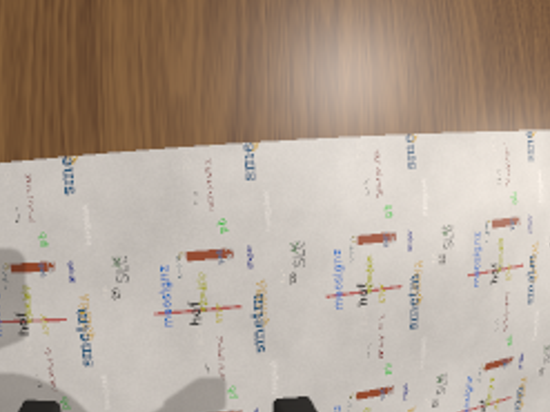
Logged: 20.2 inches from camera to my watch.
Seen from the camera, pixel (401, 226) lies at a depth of 7.2 inches.
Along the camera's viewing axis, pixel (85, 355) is 6.3 inches out.
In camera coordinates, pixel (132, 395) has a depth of 6.5 inches.
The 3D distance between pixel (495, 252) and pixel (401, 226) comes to 1.9 inches.
